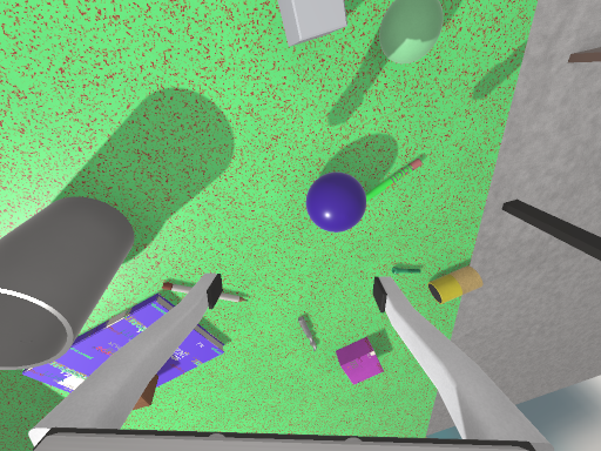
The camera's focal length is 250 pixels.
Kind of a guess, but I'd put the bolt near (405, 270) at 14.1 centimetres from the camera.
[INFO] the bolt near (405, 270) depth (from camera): 34.2 centimetres
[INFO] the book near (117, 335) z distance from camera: 28.9 centimetres
